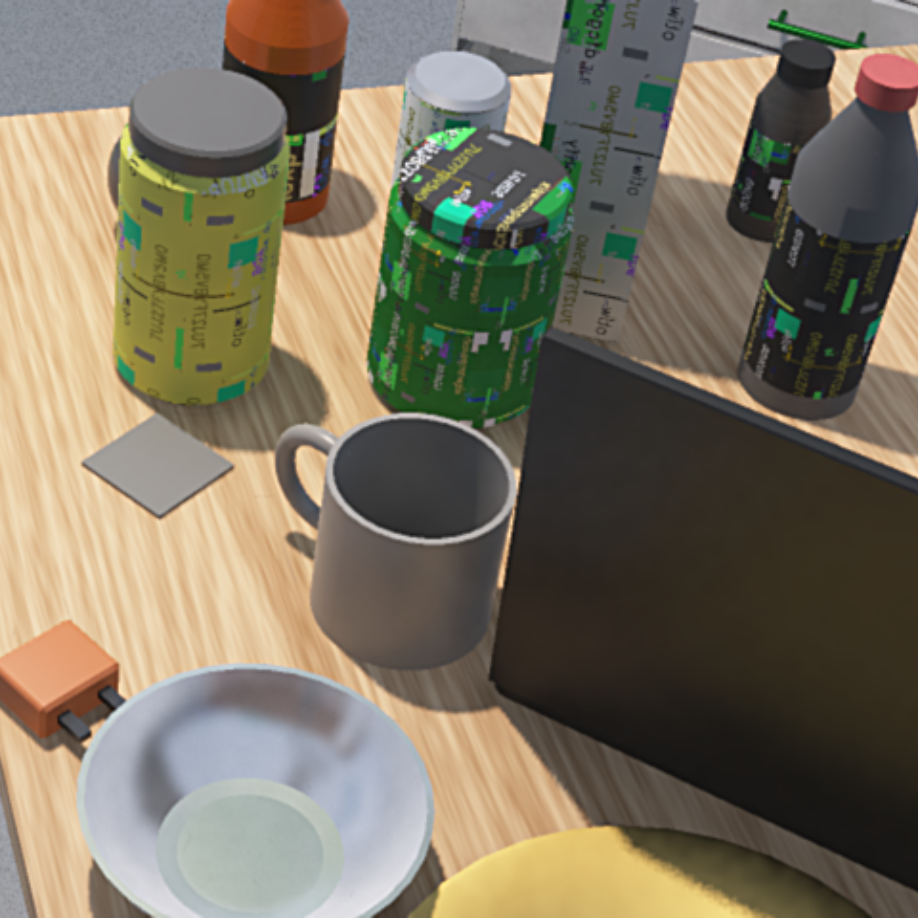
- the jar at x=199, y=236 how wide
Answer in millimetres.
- 77 millimetres wide.
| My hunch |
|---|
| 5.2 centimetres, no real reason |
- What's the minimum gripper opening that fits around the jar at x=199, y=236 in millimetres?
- 77 millimetres
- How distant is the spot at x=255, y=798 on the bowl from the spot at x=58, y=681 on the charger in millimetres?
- I'd say 96 millimetres.
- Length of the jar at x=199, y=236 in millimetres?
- About 164 millimetres.
